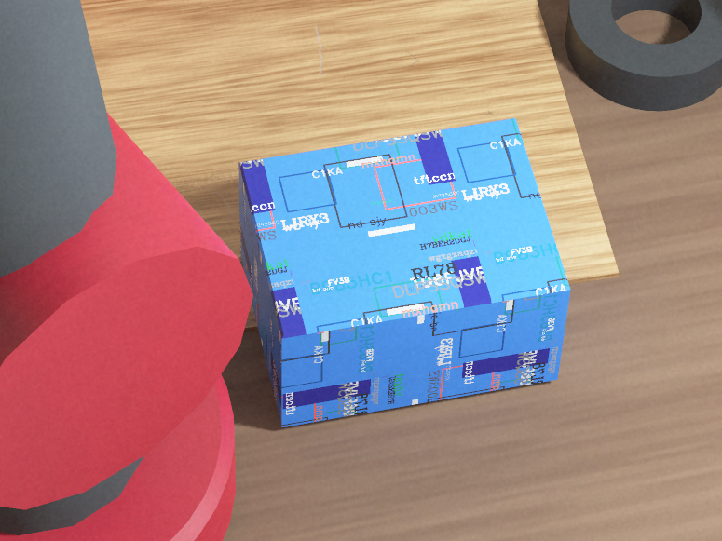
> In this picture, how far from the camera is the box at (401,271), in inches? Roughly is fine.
approximately 35 inches
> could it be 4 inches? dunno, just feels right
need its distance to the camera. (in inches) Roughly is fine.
approximately 35 inches
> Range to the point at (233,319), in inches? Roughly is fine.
approximately 31 inches
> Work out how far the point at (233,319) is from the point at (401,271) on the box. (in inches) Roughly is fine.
approximately 4 inches
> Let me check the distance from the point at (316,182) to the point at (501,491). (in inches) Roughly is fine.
approximately 5 inches
